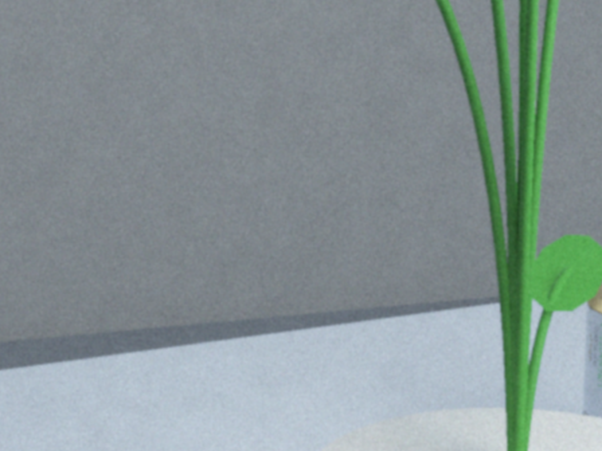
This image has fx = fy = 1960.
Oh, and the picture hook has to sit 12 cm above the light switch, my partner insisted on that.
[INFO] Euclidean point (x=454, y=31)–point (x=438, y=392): 54.1 cm
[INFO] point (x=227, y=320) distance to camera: 412.4 cm
